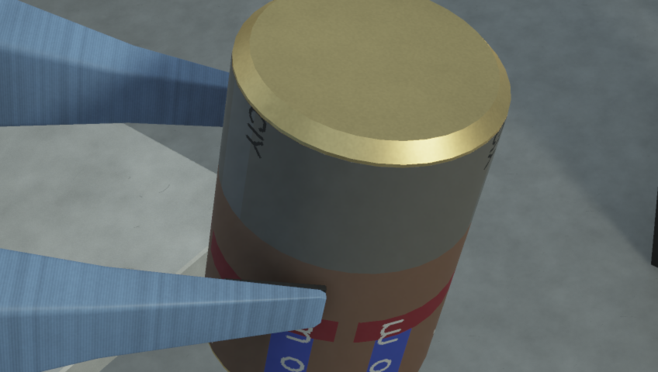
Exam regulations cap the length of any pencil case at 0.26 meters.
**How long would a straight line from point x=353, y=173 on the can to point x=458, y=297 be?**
approx. 1.623 meters

